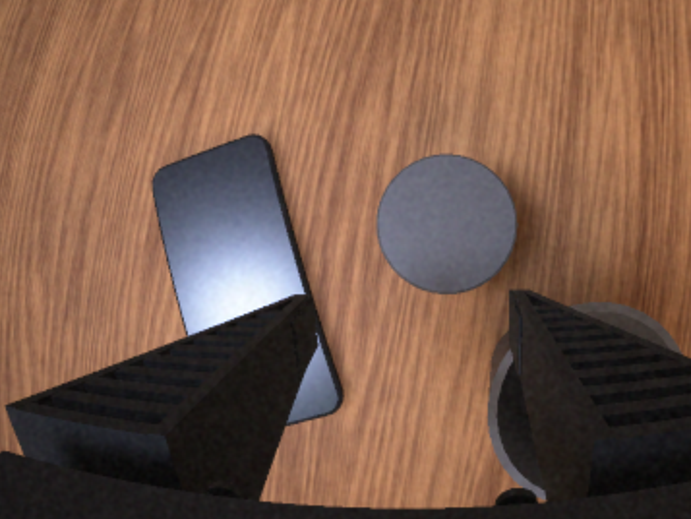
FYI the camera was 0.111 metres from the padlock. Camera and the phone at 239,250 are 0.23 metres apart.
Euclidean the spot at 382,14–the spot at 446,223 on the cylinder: 0.116 metres
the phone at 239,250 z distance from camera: 0.23 metres
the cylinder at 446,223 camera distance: 0.182 metres
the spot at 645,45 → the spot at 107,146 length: 0.272 metres
